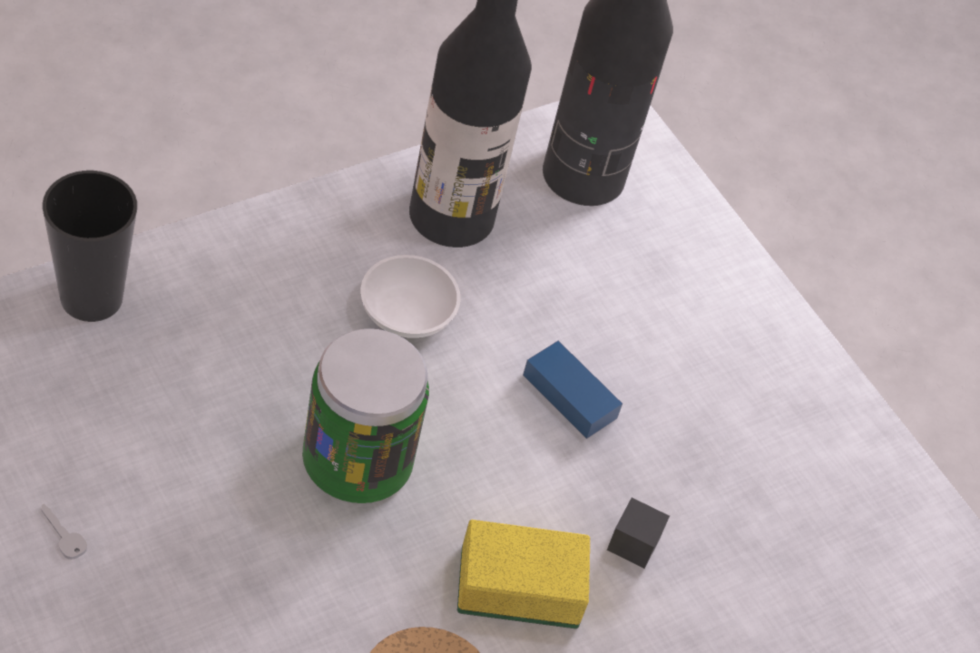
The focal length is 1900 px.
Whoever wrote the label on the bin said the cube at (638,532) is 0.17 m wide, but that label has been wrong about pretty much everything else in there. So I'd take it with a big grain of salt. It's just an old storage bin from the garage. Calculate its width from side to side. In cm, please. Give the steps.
Depth ≈ 143.8 cm
Endpoints: (617, 522), (657, 542)
Size in pixels = √((657 - 617)² + (542 - 522)²) = 45 px
Real size = depth × size in pixels / focal length = 143.8 × 45 / 1900 = 3.4 cm
